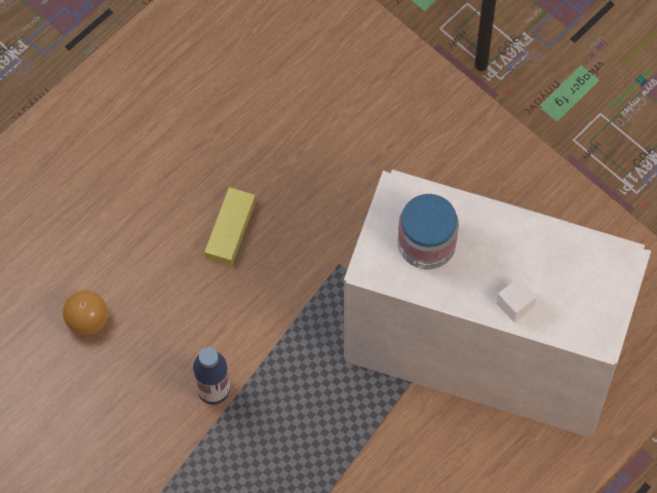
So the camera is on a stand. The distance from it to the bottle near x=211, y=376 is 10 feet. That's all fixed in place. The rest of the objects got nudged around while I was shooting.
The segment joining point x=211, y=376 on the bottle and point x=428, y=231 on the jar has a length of 1.3 feet.
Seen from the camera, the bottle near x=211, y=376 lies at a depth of 10 feet.
